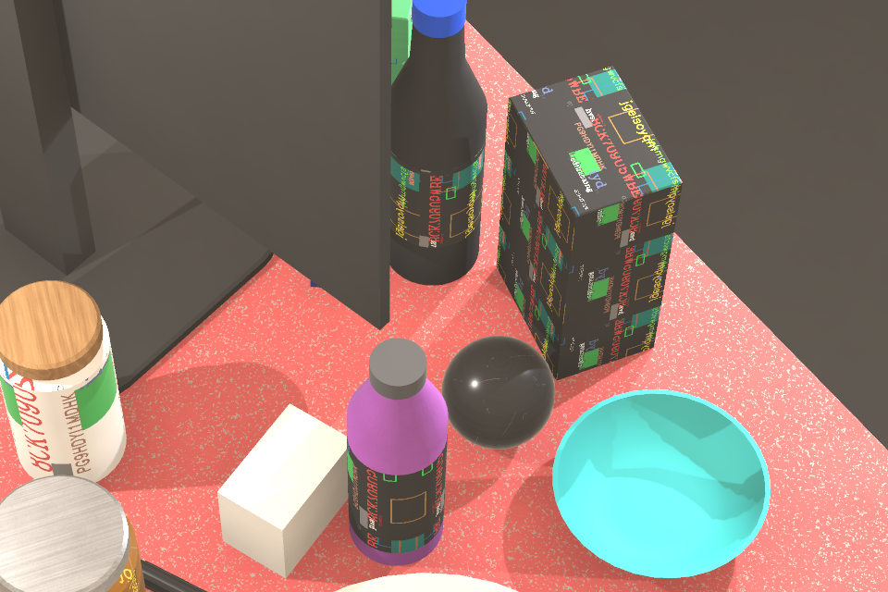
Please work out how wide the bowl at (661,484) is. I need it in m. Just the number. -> 0.12
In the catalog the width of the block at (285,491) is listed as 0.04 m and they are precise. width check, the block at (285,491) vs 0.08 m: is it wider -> Nope.
